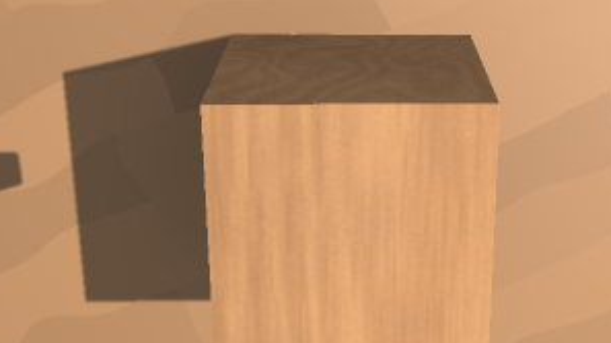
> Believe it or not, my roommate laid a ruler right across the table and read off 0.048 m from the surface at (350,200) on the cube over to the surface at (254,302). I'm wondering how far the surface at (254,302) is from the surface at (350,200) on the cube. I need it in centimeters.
4.8 centimeters
